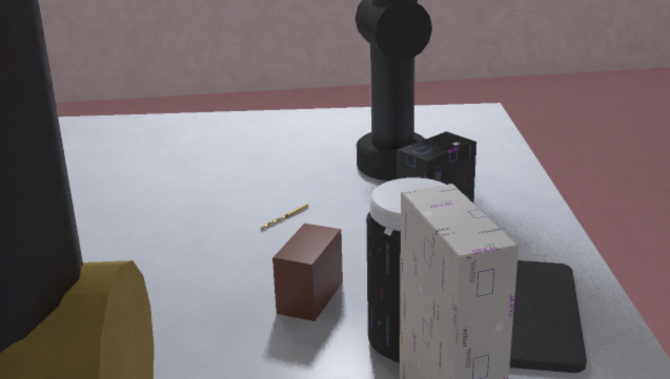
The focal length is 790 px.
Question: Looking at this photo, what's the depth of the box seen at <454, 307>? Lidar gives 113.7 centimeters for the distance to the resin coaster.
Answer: around 47.4 centimeters

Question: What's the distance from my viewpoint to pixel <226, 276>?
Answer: around 76 centimeters

